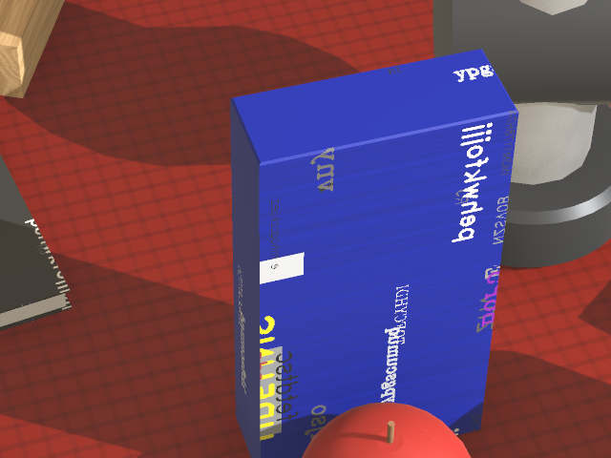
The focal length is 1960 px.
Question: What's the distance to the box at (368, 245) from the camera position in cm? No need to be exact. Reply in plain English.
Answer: The camera depth at the box at (368, 245) is 71 cm.

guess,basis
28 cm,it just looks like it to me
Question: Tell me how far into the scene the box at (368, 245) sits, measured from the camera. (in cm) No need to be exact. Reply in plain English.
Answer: Along the camera's viewing axis, the box at (368, 245) is 71 cm out.

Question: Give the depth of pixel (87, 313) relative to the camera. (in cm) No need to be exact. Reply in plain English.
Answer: In camera coordinates, pixel (87, 313) has a depth of 86 cm.

